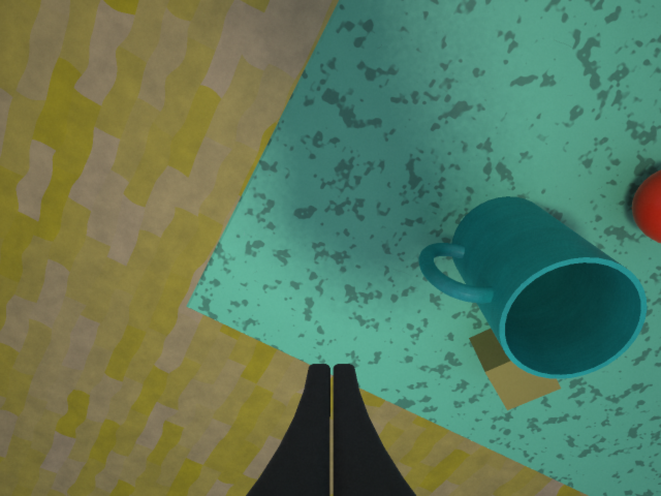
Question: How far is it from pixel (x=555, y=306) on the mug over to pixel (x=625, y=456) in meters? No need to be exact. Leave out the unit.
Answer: 0.25

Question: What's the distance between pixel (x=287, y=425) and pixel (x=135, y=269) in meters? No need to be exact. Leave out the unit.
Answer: 0.65

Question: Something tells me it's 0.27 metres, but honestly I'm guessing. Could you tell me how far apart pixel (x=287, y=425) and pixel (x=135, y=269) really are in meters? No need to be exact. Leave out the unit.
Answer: 0.65

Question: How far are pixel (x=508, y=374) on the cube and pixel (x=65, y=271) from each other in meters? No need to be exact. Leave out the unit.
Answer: 1.15

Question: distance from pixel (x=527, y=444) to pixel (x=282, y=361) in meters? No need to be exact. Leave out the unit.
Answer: 0.87

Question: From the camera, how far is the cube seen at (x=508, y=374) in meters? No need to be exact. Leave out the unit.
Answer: 0.33

